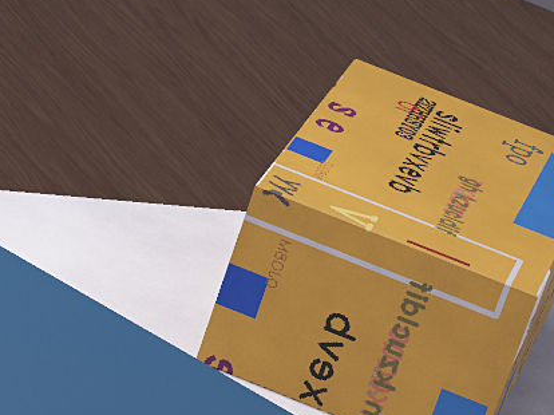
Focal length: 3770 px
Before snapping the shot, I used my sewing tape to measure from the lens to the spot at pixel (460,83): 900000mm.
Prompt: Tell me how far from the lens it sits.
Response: I think there's been a mix-up: it looks like 3956mm, not 900000mm.

